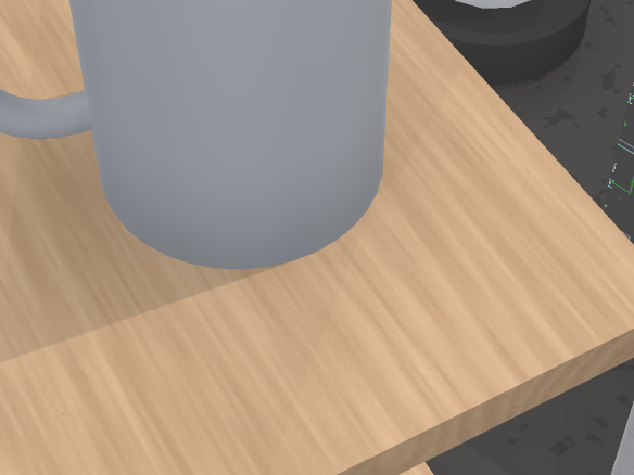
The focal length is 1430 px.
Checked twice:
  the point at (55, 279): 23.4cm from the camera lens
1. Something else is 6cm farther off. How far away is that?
29.4cm
